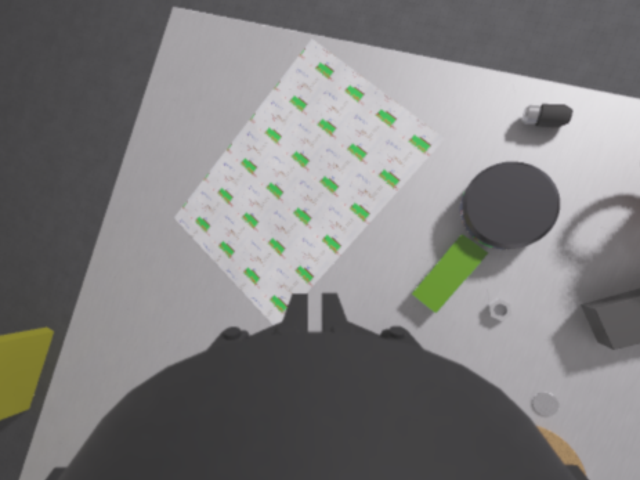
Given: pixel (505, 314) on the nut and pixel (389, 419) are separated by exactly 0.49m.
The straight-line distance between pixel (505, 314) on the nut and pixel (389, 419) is 0.49m.
